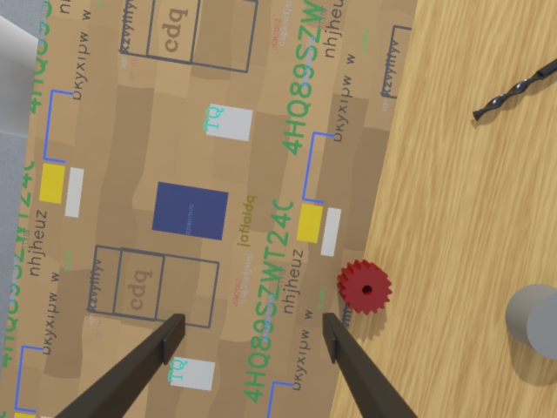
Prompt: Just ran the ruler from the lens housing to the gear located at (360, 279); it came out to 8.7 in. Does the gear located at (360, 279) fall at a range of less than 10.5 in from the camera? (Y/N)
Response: Y.

